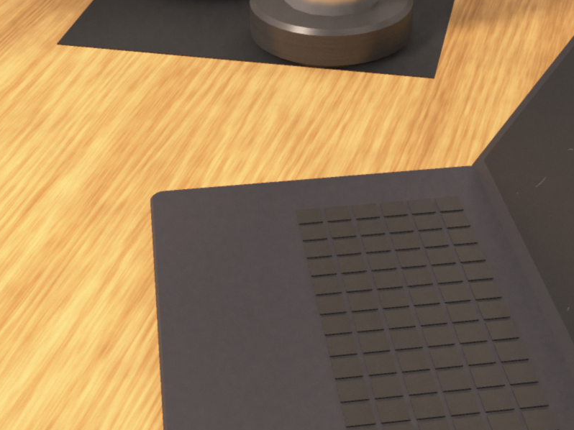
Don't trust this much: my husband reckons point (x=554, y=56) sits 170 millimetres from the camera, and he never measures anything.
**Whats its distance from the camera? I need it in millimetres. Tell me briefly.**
Roughly 1027 millimetres.

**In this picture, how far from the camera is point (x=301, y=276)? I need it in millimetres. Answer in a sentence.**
It's about 764 millimetres away.

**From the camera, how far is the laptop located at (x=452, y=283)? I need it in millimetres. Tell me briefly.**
Looks like 755 millimetres.

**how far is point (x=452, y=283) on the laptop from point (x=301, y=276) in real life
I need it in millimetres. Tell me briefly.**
Somewhere around 94 millimetres.

